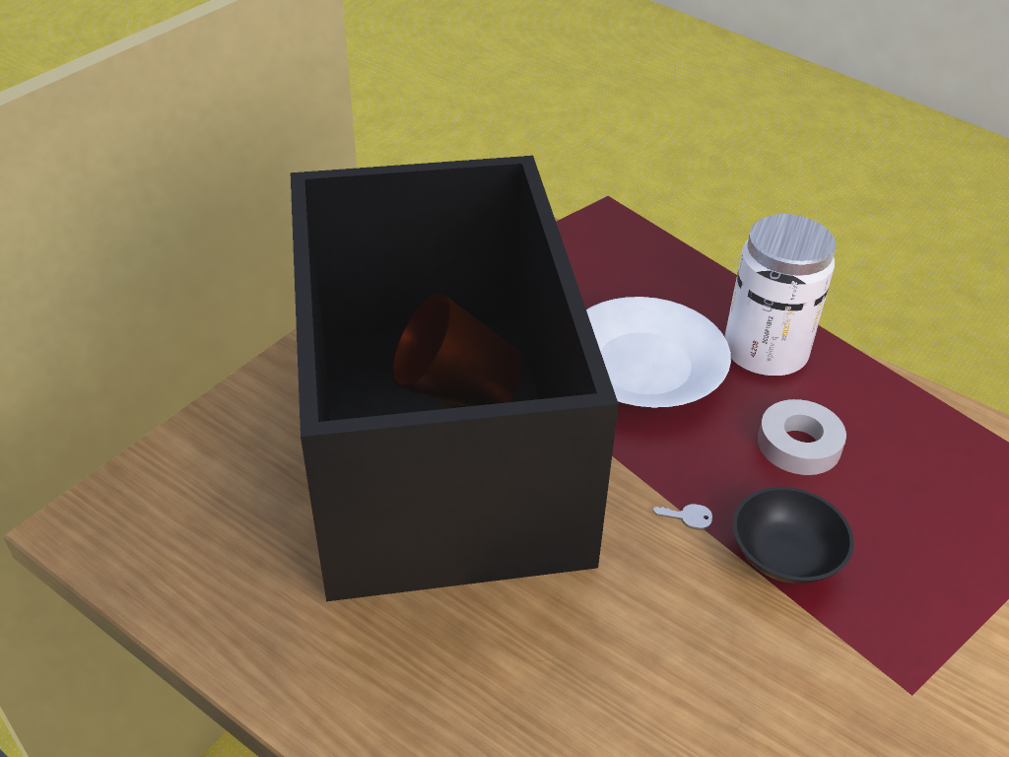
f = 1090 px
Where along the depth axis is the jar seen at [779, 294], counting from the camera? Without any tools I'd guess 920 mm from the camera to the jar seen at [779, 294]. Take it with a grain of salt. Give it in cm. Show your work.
Physical size ≈ 7.4 cm
Opposite edges: (735, 284), (822, 305)
Apparent size = √((822 - 735)² + (305 - 284)²) = 89 px
Depth = focal length · physical size / apparent size = 1090 · 7.4 / 89 = 90.6 cm
